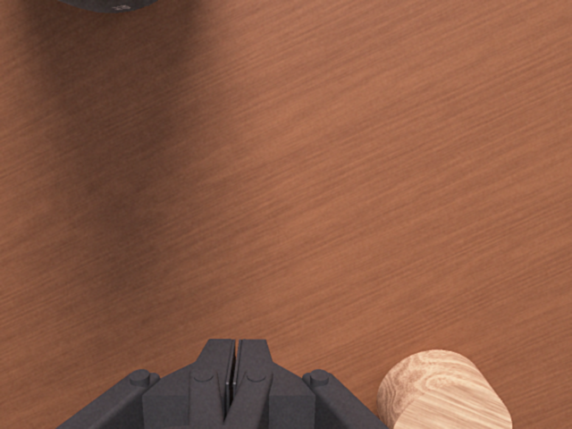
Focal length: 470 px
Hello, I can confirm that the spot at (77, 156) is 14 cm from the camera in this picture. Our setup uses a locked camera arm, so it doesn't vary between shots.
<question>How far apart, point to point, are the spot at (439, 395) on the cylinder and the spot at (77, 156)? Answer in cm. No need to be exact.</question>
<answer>I get 13 cm.</answer>
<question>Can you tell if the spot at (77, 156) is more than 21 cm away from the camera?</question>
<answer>No</answer>
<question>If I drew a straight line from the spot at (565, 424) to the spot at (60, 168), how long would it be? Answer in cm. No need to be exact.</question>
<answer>It comes to 20 cm.</answer>
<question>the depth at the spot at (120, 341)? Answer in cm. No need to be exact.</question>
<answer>The depth is 16 cm.</answer>
